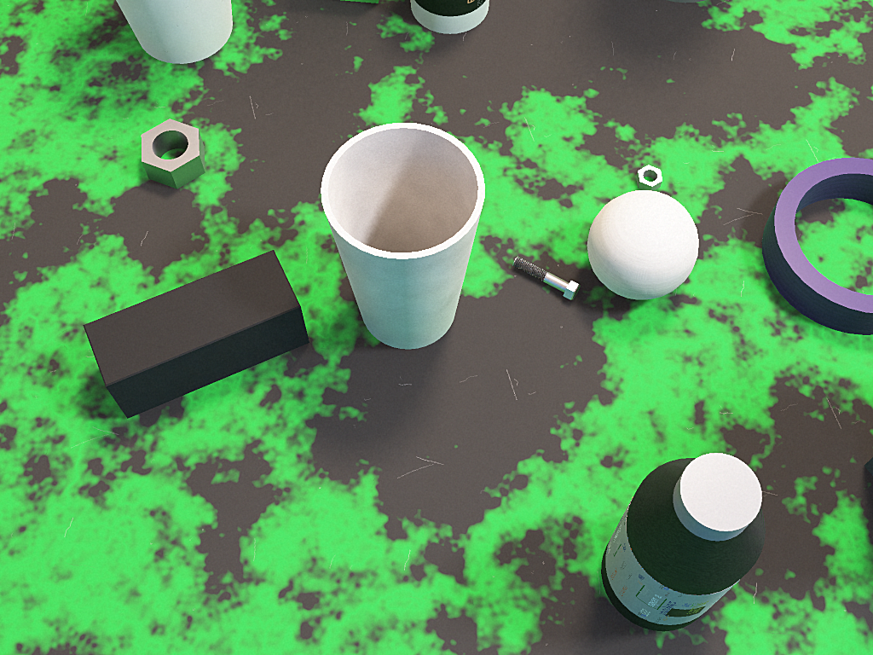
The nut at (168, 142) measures 0.035 m across.
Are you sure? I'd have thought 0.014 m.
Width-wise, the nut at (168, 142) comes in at 0.035 m.
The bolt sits 0.562 m from the camera.
